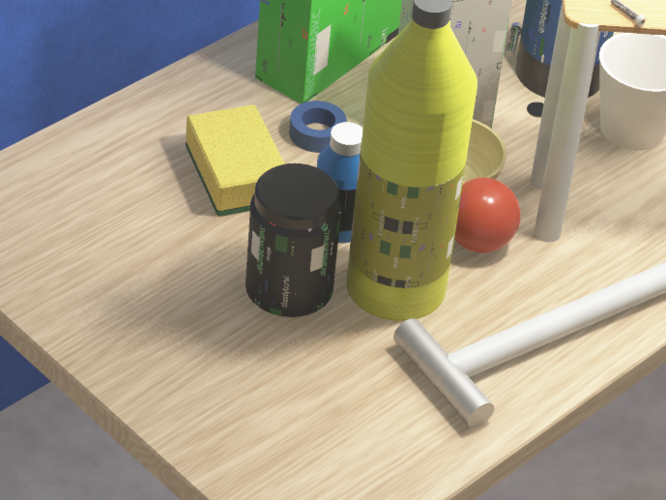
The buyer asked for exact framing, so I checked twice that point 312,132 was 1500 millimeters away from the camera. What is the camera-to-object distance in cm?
150cm.
